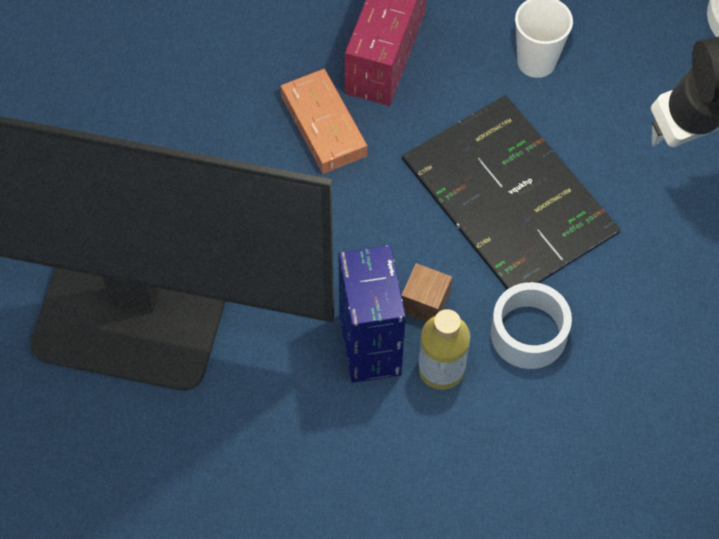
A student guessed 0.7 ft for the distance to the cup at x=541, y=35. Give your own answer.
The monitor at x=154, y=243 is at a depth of 6 ft.
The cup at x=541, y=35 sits 7.2 ft from the camera.
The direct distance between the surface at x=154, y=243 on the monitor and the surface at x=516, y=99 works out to 2 ft.
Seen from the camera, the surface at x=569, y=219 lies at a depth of 6.9 ft.
